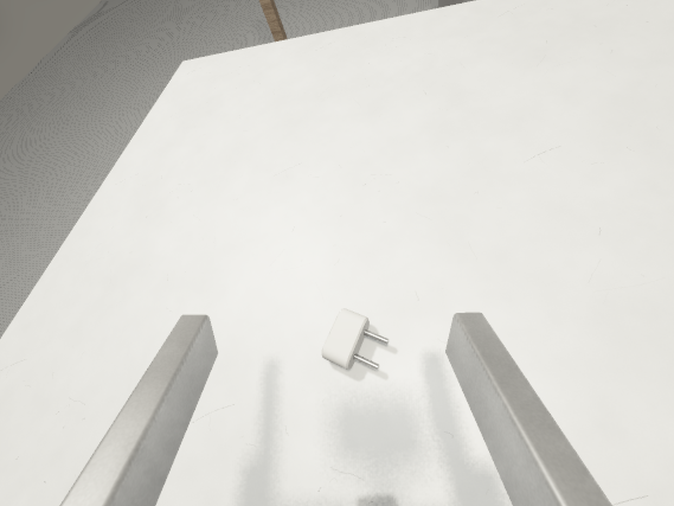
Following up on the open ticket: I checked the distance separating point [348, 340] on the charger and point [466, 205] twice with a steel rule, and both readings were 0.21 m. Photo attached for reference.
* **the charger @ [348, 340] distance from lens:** 0.298 m
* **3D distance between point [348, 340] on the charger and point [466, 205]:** 0.21 m
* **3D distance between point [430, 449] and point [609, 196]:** 0.313 m
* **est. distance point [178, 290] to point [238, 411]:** 0.184 m
